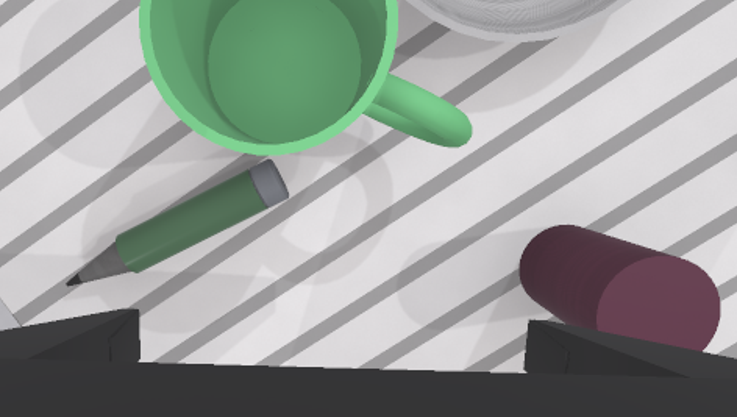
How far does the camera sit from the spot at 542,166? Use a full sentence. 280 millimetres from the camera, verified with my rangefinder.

The spot at 542,166 has a depth from the camera of 280 millimetres.

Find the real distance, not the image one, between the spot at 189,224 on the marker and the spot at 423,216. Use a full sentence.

The straight-line distance between the spot at 189,224 on the marker and the spot at 423,216 is 114 millimetres.

